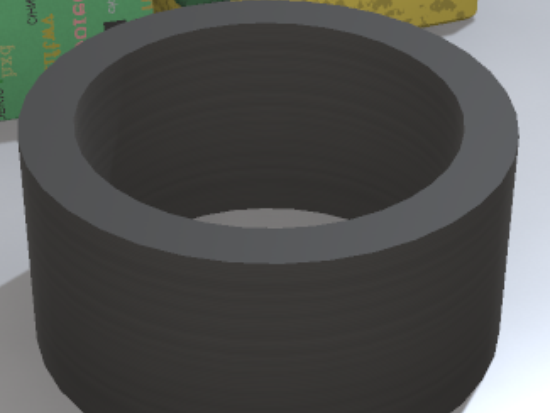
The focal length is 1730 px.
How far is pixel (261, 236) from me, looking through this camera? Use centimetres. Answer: 30.6 centimeters
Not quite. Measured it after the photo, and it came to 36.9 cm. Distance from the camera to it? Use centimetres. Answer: 36.9 centimeters
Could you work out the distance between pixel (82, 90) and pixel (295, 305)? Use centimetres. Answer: 8.7 centimeters
